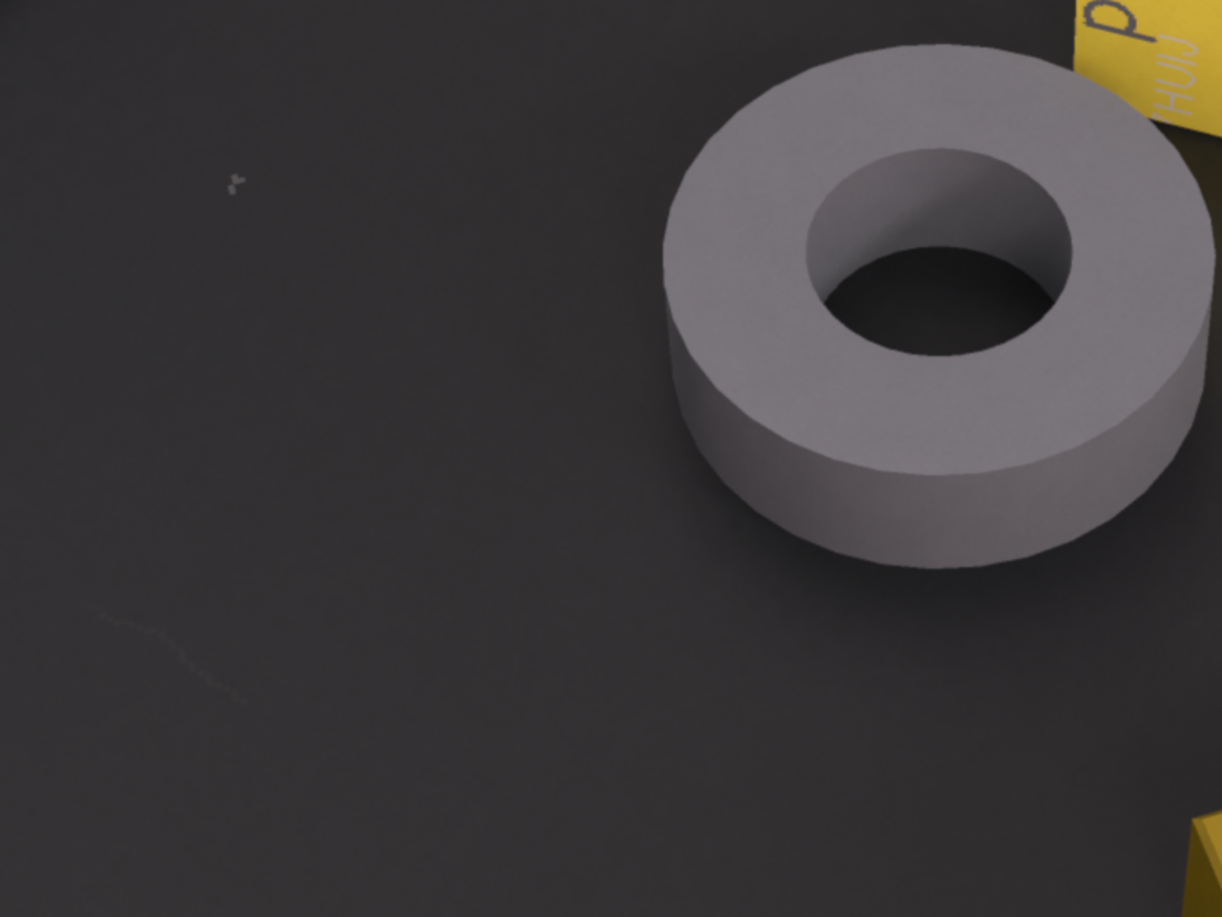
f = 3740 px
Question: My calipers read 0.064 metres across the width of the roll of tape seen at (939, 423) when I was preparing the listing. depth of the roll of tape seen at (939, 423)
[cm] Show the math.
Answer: Physical size = 6.4 cm, as given
Edge pixels: (667, 306), (1210, 306)
Size in the image = 1210 - 667 = 543 px
Depth = focal length × physical size / size in the image = 3740 × 6.4 / 543 = 44.1 cm
